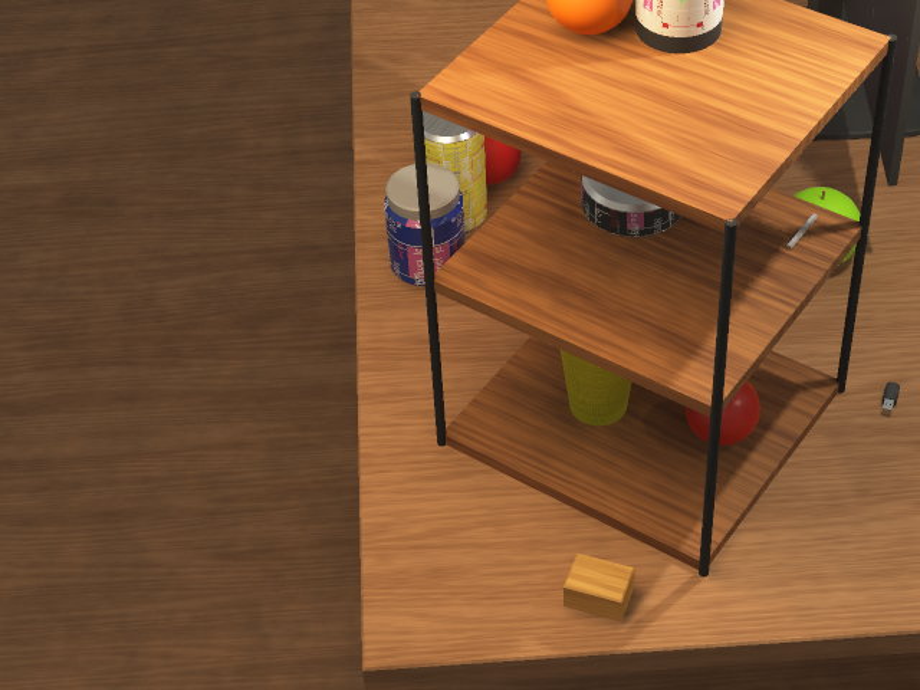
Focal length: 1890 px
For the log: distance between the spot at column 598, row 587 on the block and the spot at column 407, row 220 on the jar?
0.42 metres
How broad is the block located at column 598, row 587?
0.05 metres
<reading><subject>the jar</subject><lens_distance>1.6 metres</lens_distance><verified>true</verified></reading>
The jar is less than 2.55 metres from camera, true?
Yes
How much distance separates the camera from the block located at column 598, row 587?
1.39 metres
